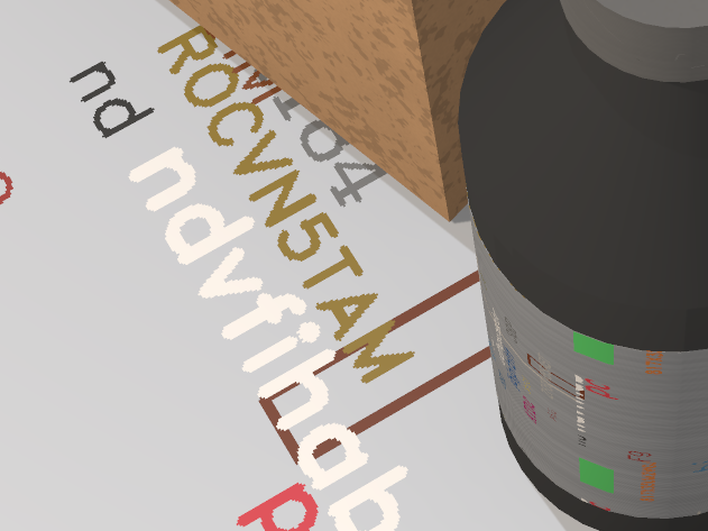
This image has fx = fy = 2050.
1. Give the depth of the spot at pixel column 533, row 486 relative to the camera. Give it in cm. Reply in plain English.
It's roughly 38.4 centimeters from the lens.
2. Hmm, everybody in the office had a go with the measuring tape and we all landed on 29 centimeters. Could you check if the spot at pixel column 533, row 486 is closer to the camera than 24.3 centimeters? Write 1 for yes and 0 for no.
0
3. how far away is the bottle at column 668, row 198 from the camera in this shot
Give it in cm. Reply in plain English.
That's 20 centimeters.
